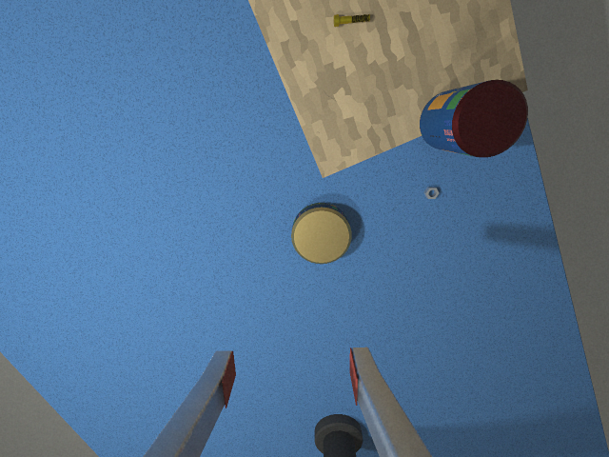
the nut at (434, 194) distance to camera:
44 cm
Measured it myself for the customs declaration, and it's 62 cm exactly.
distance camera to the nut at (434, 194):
62 cm
